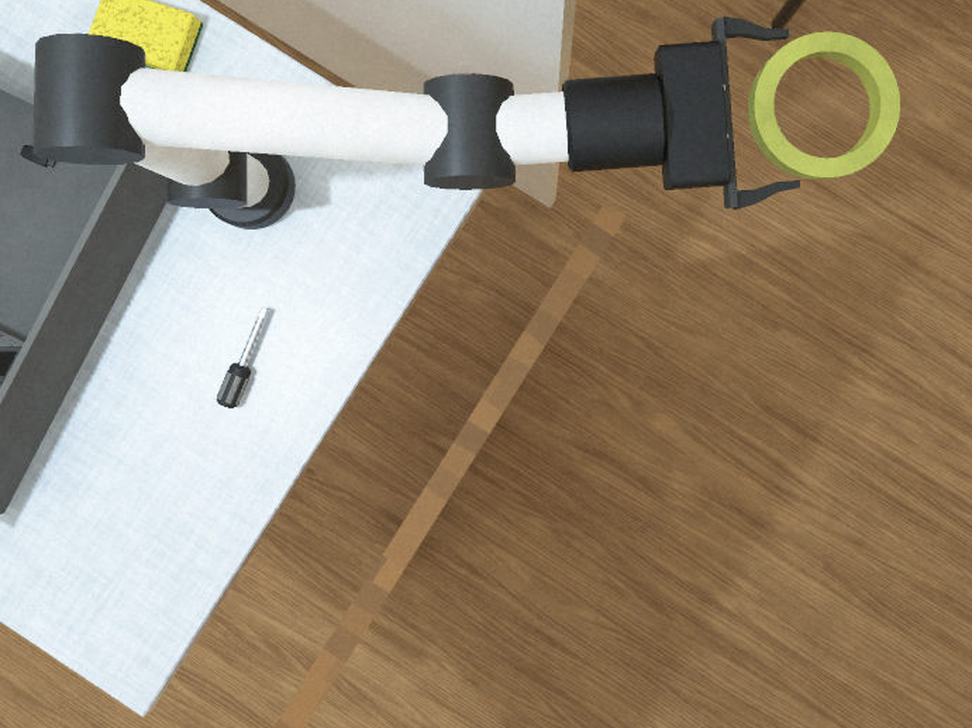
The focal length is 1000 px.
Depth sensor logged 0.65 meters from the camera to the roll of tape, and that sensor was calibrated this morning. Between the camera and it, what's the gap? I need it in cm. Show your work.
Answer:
Distance from the camera: about 65.0 cm (your figure)
No estimate is needed, so the answer is 65.0 cm.
